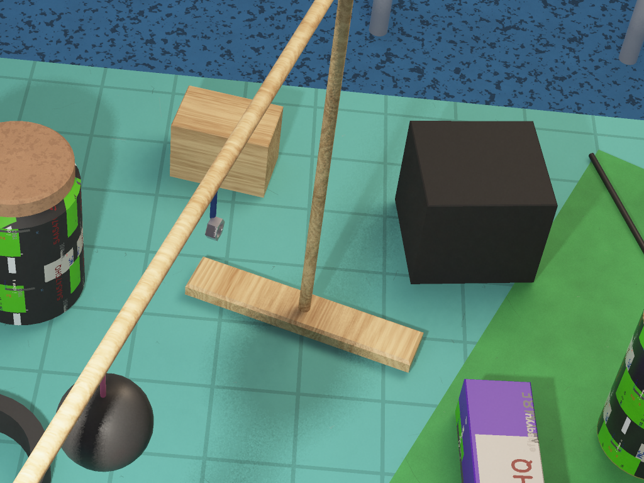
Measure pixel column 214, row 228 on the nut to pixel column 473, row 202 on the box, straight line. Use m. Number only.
0.334
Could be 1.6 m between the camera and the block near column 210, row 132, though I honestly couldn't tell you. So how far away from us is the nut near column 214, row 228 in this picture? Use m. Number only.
0.628
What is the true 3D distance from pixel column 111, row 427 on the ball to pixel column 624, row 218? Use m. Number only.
0.581
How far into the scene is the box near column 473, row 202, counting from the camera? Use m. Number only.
0.927
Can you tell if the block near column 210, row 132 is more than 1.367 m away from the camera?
no
